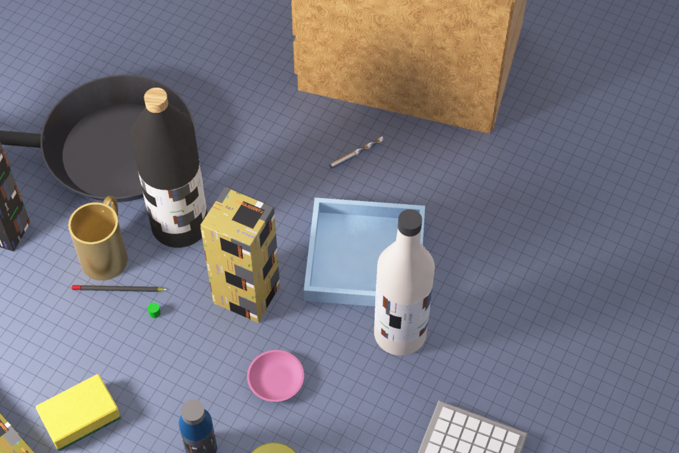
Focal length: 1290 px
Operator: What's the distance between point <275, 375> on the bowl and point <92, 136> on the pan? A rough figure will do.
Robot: 52 cm.
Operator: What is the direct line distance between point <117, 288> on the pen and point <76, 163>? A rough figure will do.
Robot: 24 cm.
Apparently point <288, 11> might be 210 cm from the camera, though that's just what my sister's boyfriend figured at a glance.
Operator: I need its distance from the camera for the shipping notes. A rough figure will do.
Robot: 219 cm.
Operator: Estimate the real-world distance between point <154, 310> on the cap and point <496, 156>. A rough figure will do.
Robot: 59 cm.
